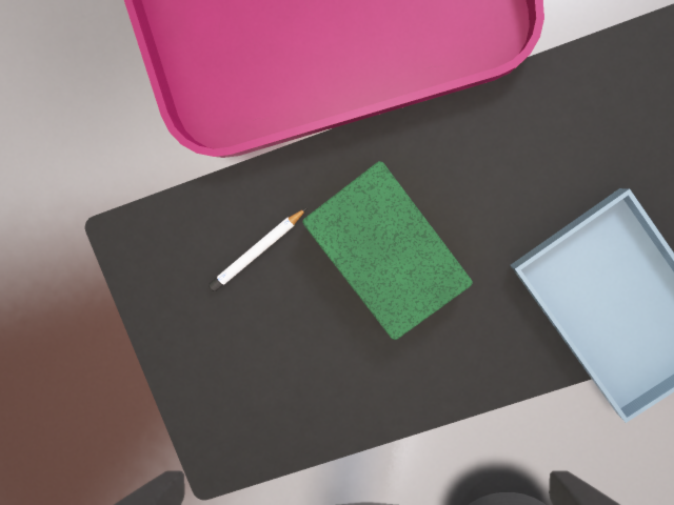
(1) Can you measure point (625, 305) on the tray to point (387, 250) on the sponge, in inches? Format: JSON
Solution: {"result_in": 7.3}
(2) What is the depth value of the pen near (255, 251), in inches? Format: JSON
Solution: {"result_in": 17.1}
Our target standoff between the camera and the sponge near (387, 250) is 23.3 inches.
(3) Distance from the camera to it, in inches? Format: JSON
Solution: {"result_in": 15.8}
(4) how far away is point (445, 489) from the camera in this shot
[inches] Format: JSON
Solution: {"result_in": 17.9}
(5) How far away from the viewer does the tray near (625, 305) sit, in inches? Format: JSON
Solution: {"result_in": 16.5}
